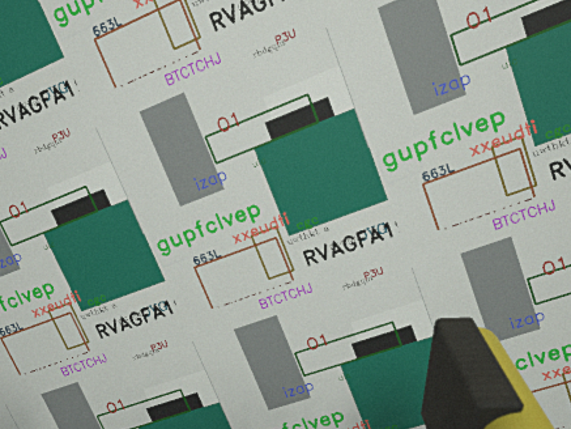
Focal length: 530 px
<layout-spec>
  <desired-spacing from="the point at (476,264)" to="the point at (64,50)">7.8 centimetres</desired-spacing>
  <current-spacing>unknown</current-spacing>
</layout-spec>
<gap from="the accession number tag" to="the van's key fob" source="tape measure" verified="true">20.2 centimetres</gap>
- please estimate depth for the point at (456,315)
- 13.9 centimetres
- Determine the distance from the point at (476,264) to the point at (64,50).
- 11.8 centimetres
